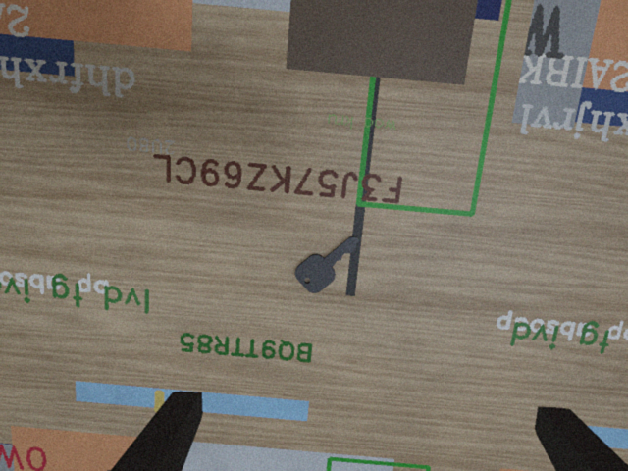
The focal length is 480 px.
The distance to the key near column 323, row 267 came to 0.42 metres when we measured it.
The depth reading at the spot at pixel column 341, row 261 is 0.42 metres.
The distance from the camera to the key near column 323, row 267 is 0.42 metres.
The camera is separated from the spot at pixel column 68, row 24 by 0.38 metres.
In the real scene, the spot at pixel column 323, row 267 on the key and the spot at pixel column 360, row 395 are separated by 0.13 metres, point to point.
